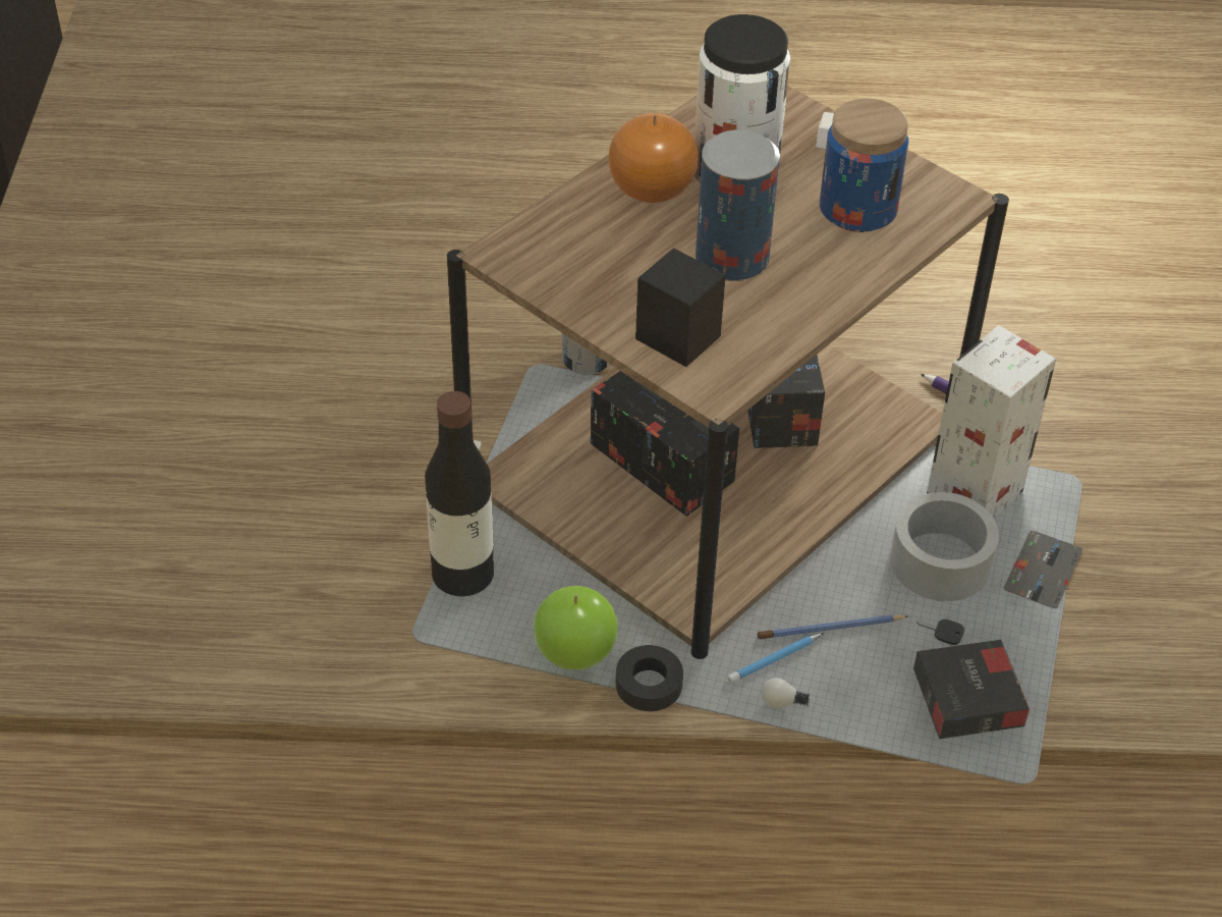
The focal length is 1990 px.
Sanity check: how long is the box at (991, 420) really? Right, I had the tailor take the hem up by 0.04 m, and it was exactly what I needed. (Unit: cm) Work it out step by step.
Distance ≈ 191.4 cm
Edge pixels: (970, 497), (1011, 332)
Span in pixels = sqrt((1011 - 970)^2 + (497 - 332)^2) = 170 px
Physical span = distance * span in pixels / focal length = 191.4 * 170 / 1990 = 16.4 cm
